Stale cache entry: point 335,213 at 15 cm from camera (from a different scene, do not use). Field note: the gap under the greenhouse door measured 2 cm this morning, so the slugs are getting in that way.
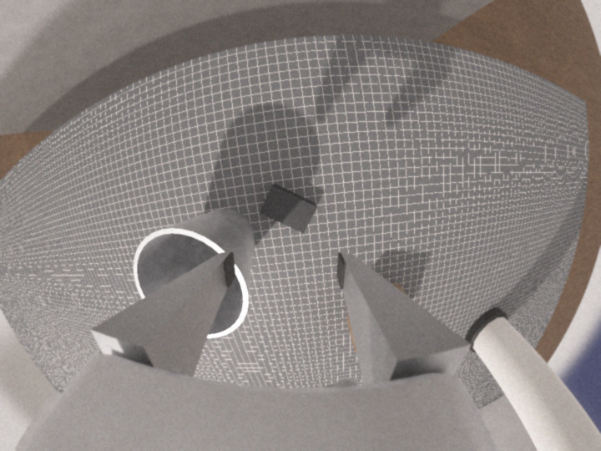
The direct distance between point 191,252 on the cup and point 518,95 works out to 45 cm.
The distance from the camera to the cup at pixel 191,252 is 21 cm.
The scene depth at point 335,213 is 23 cm.
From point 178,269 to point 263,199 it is 11 cm.
